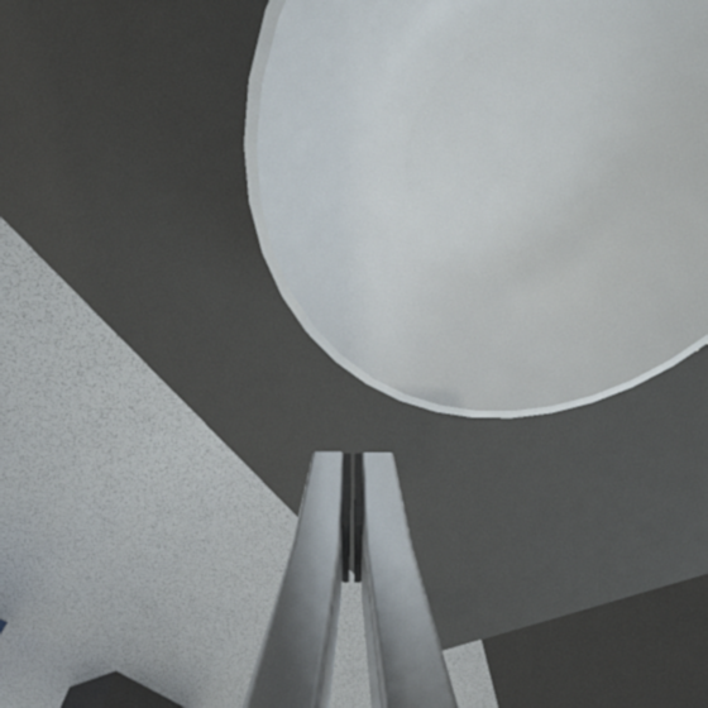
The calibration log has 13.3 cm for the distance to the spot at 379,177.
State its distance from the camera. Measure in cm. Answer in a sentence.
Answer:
The spot at 379,177 sits 13.3 cm from the camera.
